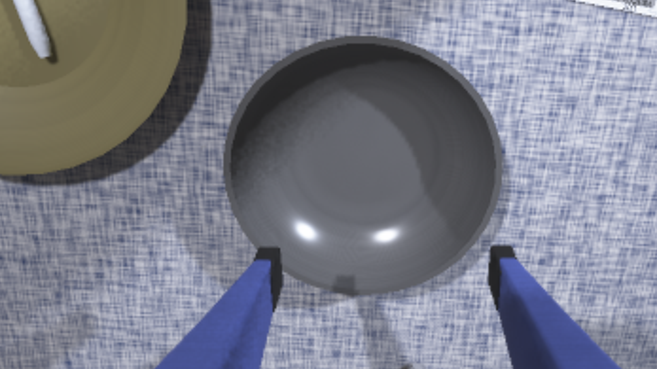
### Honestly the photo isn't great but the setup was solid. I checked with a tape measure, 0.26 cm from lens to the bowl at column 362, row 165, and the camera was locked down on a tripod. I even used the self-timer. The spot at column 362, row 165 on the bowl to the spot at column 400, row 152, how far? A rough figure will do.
approximately 0.02 metres

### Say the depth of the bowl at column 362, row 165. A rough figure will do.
That 0.26 cm doesn't fit this picture. I'd estimate 0.26 metres.

